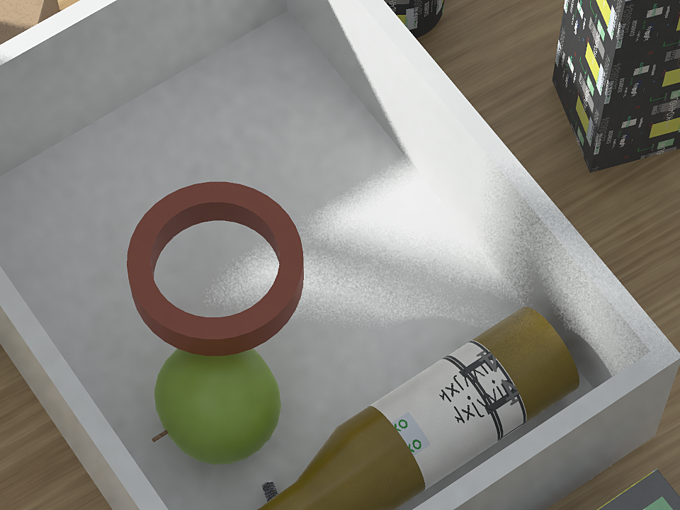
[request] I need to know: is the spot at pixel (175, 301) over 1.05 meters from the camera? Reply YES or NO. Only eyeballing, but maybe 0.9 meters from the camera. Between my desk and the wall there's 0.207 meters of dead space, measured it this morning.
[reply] YES
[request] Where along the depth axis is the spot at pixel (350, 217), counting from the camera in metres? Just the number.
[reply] 1.33
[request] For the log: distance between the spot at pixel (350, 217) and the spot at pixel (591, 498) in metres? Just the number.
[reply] 0.241
